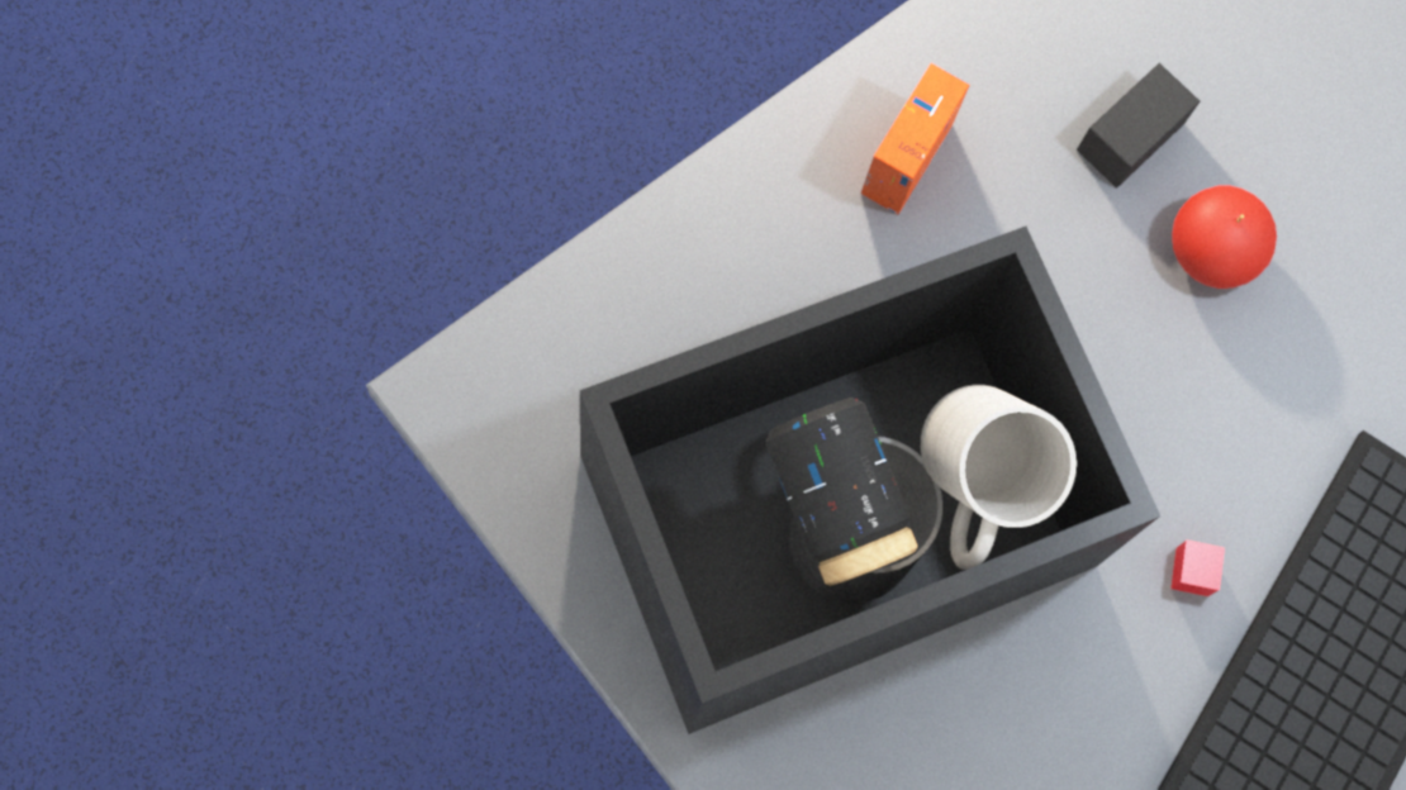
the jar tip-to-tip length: 0.1 meters
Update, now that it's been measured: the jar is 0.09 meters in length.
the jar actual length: 0.09 meters
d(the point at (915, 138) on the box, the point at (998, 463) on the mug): 0.22 meters
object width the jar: 0.06 meters
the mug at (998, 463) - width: 0.08 meters
